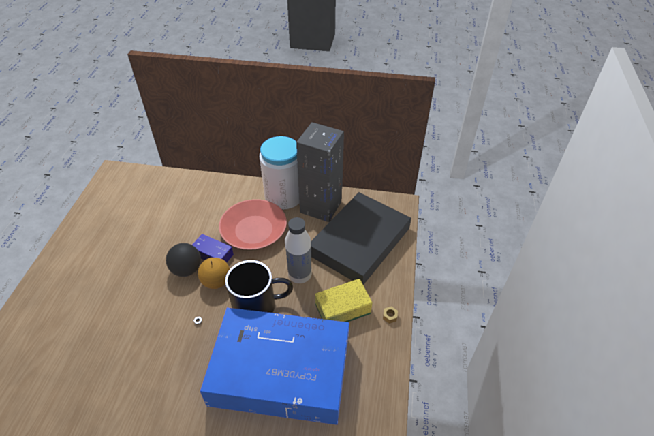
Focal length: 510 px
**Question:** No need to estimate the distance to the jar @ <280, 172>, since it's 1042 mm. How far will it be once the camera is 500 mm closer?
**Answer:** 542 mm

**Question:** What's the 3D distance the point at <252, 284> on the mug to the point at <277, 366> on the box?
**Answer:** 204 mm

